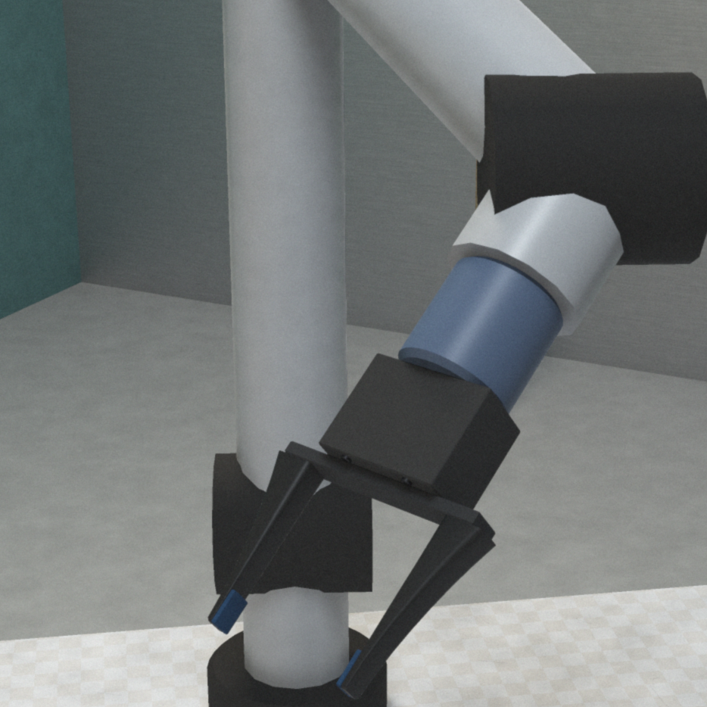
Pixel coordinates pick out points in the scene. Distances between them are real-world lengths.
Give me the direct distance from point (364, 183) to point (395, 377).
2912 millimetres.
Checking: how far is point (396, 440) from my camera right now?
682 millimetres.
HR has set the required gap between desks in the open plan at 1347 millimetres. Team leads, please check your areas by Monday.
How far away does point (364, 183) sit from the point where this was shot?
3589 millimetres.
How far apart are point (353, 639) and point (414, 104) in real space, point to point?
2523 millimetres.
